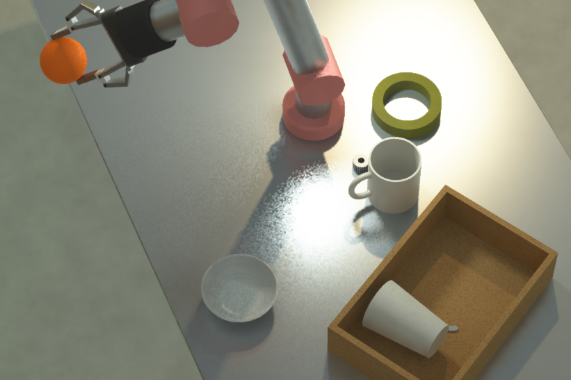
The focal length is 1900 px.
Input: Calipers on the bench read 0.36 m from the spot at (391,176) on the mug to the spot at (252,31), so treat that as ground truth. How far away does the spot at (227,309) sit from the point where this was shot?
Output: 2.83 m
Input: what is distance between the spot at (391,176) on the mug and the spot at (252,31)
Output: 0.36 m
